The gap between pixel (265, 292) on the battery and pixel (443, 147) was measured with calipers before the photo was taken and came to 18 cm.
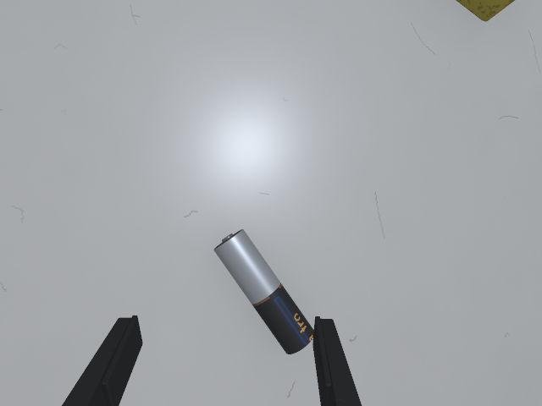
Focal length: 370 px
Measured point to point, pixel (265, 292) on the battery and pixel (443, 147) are 18 cm apart.
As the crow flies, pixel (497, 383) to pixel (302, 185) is 20.2 cm.
